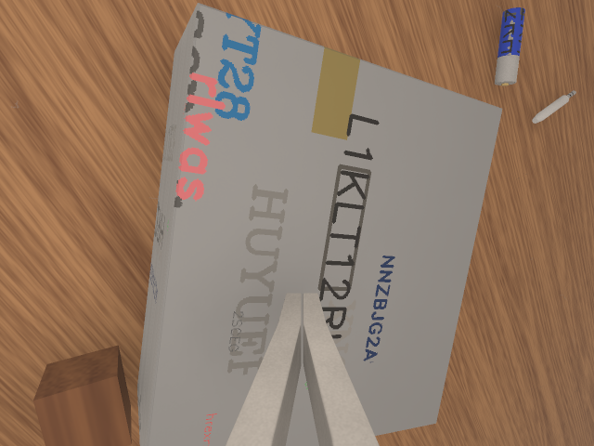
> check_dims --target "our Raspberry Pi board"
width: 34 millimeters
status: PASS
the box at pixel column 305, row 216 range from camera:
153 millimeters
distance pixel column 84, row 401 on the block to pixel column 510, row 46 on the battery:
338 millimeters
